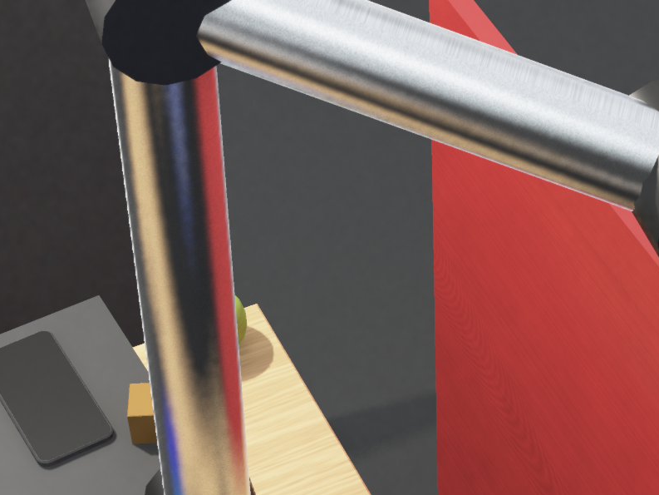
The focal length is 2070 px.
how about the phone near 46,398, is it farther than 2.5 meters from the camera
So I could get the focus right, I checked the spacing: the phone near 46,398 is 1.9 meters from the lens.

no

